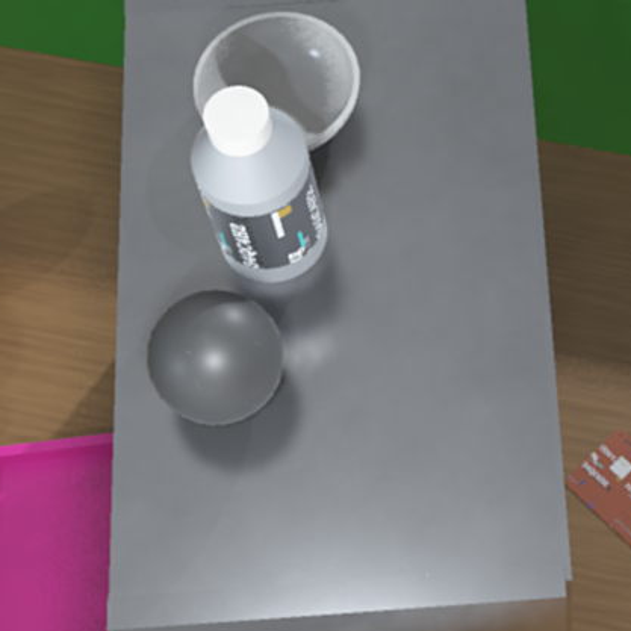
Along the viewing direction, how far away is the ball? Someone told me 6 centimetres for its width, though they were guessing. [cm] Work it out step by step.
True span ≈ 6.4 cm
Edge pixels: (147, 357), (283, 357)
Span in pixels = 283 - 147 = 136 px
Focal length ≈ 1820 px
Distance from the camera = focal length × true span / span in pixels = 1820 × 6.4 / 136 = 85.6 cm
